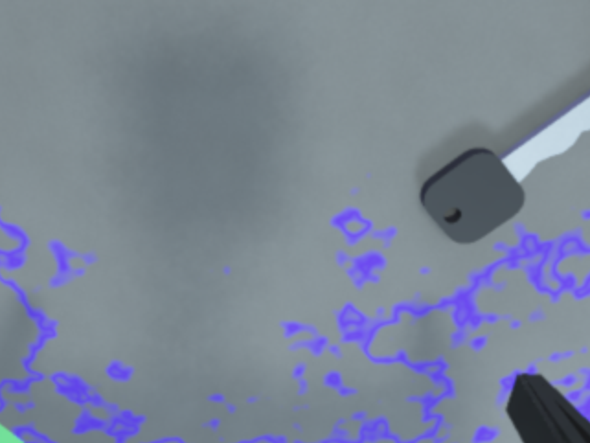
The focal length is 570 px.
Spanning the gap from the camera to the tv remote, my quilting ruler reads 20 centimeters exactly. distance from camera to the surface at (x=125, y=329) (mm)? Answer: about 148 millimetres
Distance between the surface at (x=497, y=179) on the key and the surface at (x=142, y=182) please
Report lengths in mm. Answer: about 80 millimetres
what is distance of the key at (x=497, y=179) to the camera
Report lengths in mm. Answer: about 131 millimetres
